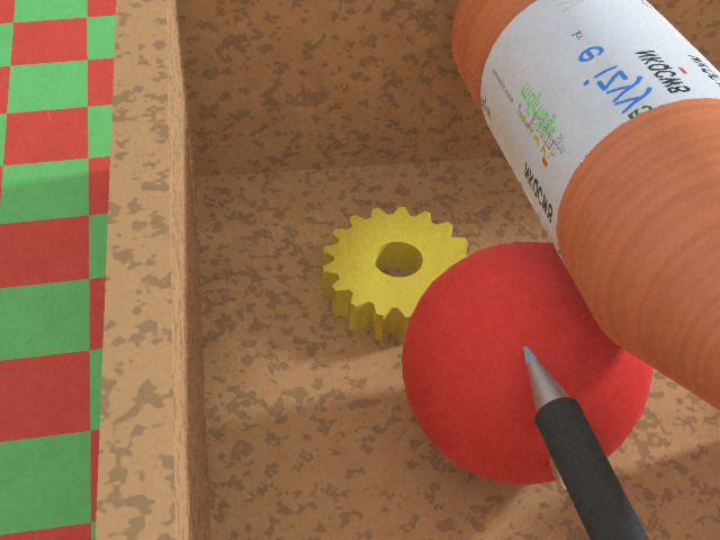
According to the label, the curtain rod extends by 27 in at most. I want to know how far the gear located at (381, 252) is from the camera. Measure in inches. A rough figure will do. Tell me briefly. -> Estimated at 15 in.
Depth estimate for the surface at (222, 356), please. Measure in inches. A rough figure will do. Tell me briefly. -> 14 in or so.
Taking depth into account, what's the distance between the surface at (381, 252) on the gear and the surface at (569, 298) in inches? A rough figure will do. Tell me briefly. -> 4 in
